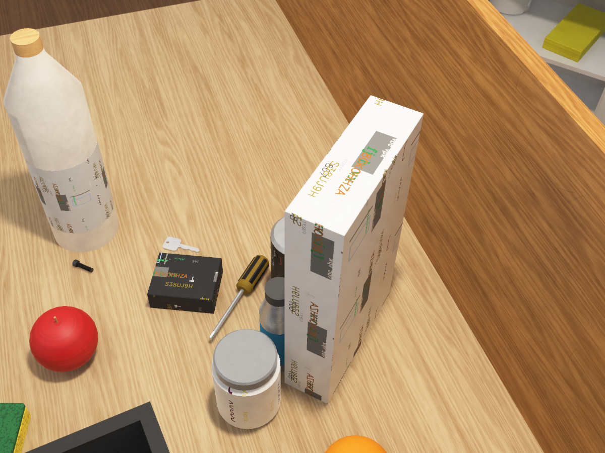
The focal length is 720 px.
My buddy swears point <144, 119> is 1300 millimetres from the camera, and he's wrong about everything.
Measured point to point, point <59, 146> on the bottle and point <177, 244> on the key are 219 millimetres apart.
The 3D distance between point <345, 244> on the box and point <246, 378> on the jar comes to 207 millimetres.
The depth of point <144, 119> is 1144 millimetres.
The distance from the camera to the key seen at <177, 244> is 976 millimetres.
